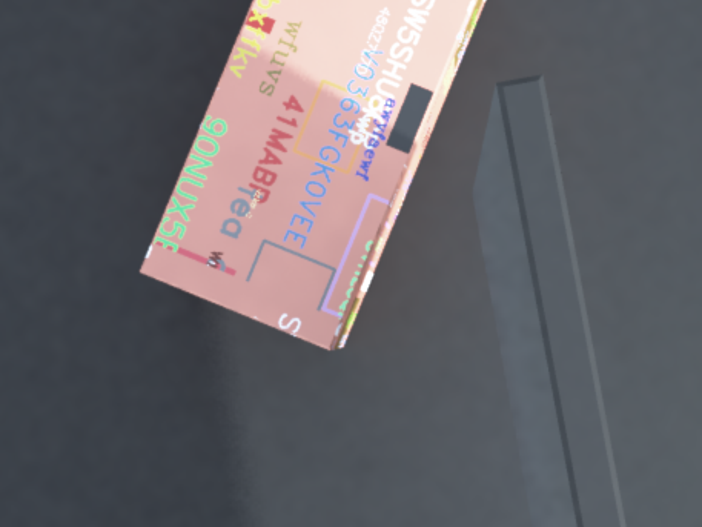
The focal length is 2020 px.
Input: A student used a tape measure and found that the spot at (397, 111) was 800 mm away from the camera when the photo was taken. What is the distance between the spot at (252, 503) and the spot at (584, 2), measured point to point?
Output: around 266 mm
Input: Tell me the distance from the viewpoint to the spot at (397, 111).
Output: 800 mm
